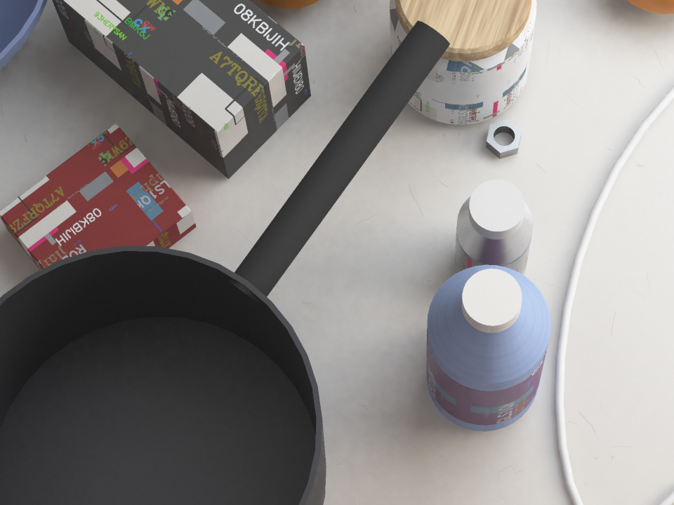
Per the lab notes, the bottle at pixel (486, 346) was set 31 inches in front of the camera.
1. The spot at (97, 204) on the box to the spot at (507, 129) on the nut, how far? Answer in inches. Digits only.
7.6
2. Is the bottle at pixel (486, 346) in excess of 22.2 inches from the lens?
Yes
